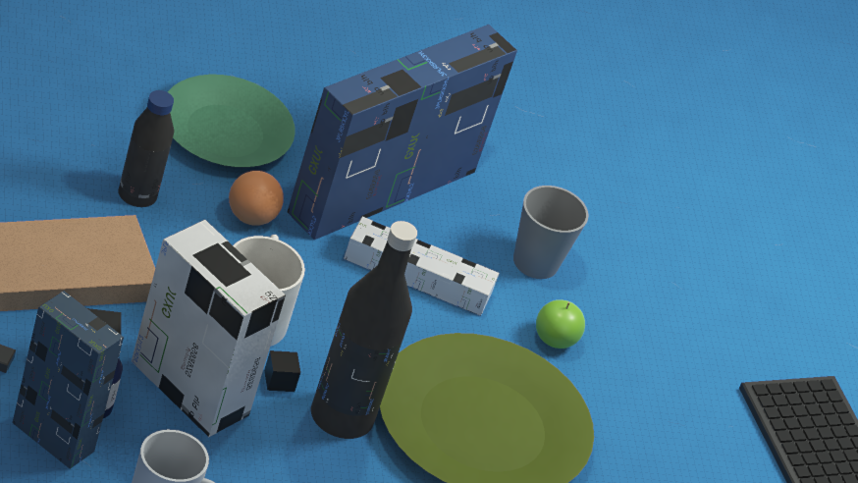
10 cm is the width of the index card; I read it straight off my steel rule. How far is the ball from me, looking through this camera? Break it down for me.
Physical size ≈ 6.6 cm
Edges: (237, 178), (275, 217)
Size in the image = √((275 − 237)² + (217 − 178)²) = 54 px
Focal length ≈ 3100 px
Depth = focal length × physical size / size in the image = 3100 × 6.6 / 54 = 378.9 cm
